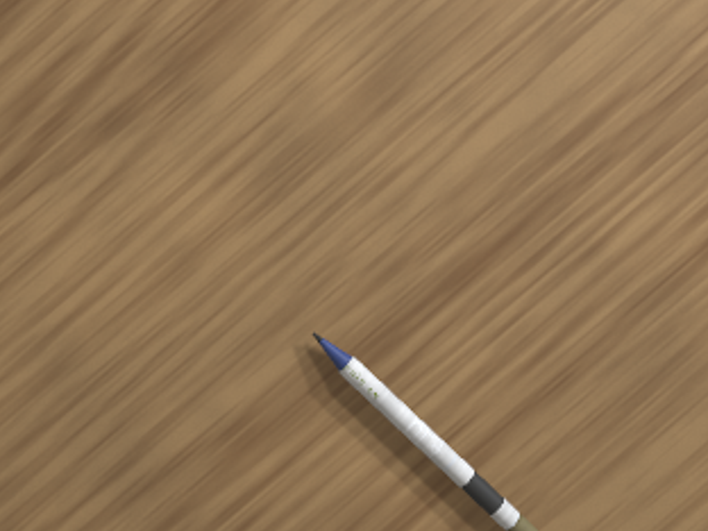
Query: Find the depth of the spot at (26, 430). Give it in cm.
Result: The camera is 29.2 centimeters from the spot at (26, 430).
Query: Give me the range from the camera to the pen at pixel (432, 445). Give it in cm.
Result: Its depth is about 28.6 centimeters.
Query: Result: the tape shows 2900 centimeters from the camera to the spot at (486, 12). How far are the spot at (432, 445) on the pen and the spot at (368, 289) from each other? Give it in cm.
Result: It's about 6.2 centimeters.
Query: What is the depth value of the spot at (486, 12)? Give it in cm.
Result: 2900 centimeters can't be right. It looks like about 28.9 centimeters.
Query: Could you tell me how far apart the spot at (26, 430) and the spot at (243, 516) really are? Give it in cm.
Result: About 8.9 centimeters.
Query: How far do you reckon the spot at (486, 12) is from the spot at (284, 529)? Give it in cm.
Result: Roughly 21.1 centimeters.
